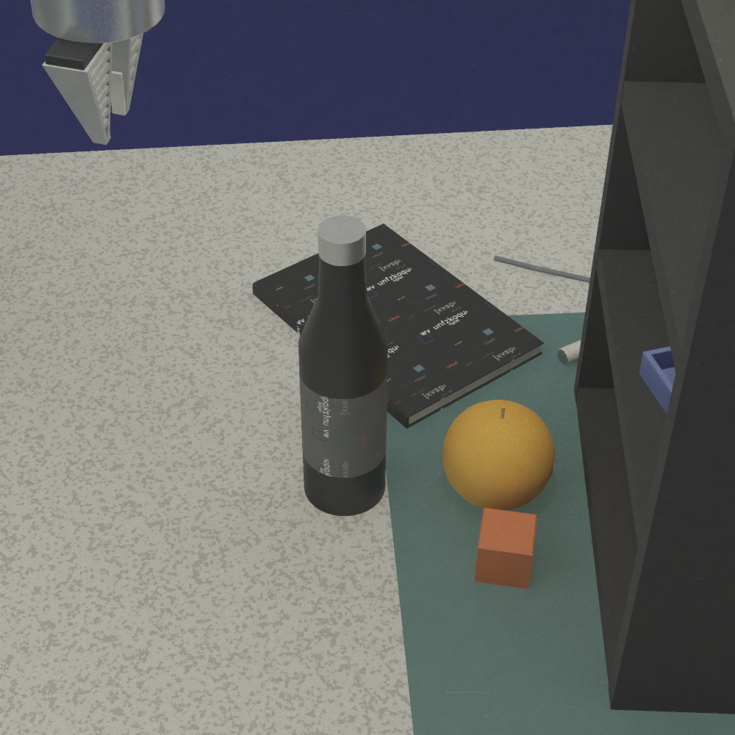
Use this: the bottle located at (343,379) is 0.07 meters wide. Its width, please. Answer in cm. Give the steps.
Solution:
Physical size ≈ 7.0 cm (your figure)
No estimate is needed, so the answer is 7.0 cm.
